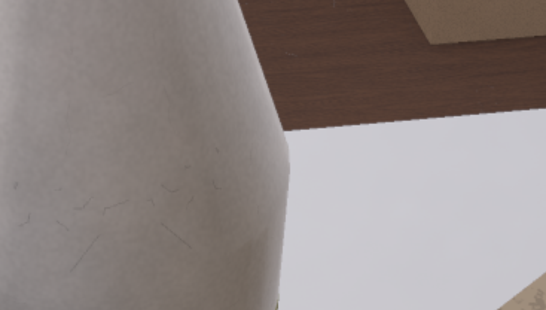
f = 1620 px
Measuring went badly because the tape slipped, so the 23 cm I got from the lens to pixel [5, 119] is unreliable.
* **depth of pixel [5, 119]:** 19 cm
